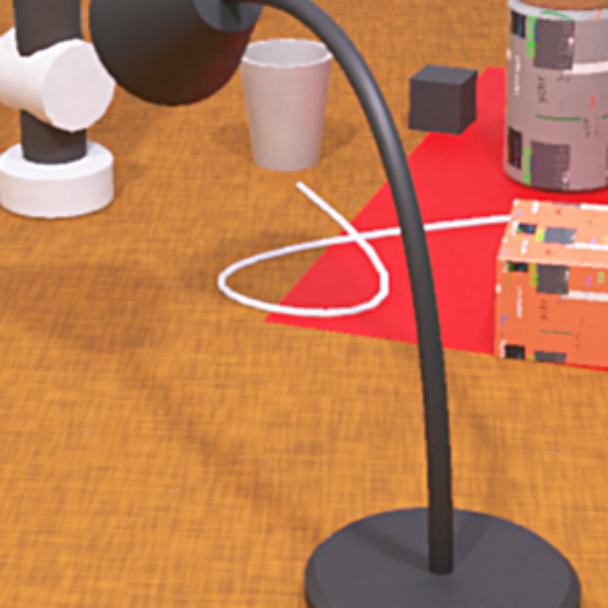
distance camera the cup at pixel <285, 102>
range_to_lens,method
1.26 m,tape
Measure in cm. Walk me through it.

Distance from the camera ≈ 126.0 cm, as given
So the depth is 126.0 cm.
